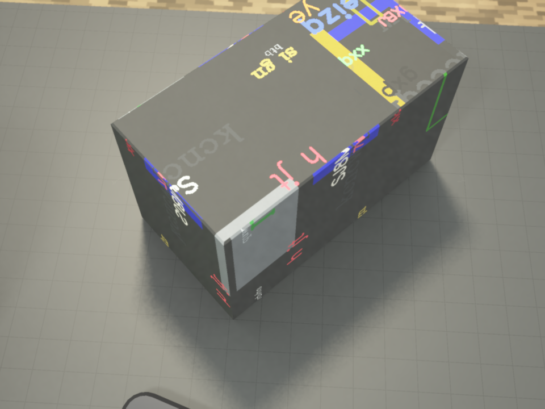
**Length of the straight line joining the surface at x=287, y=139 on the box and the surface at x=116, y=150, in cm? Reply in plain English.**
Straight-line distance, the surface at x=287, y=139 on the box to the surface at x=116, y=150: 12 centimeters.

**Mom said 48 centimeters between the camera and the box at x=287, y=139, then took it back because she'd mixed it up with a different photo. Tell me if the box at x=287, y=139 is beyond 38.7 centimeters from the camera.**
No.

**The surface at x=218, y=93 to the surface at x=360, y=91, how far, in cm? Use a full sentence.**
The surface at x=218, y=93 and the surface at x=360, y=91 are 5.4 centimeters apart.

